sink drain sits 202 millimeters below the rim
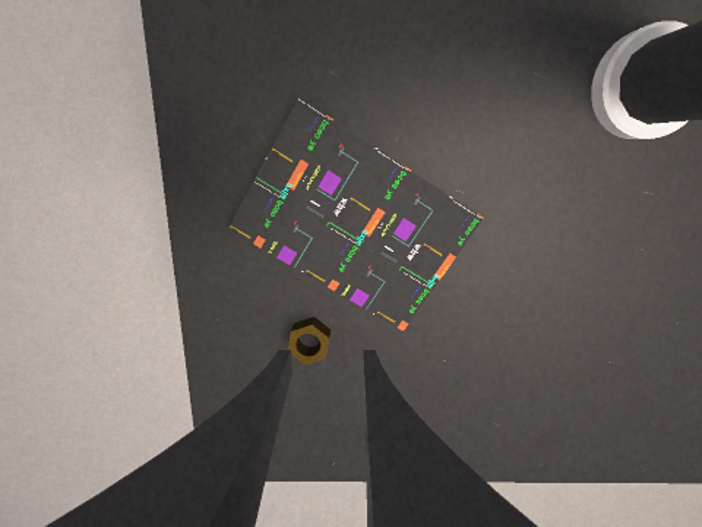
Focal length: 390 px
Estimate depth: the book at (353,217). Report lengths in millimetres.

363

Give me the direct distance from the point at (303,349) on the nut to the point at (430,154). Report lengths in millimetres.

227

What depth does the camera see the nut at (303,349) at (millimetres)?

402

